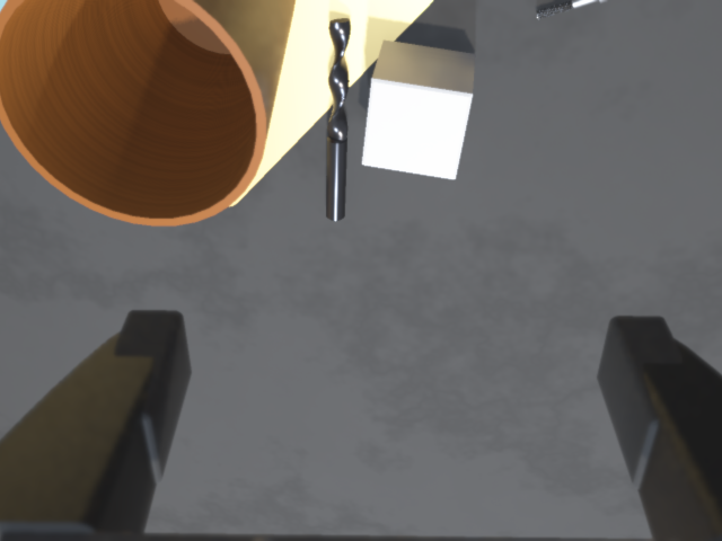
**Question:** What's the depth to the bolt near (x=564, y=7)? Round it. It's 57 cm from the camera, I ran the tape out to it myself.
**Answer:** I'll go with the given 57 cm.

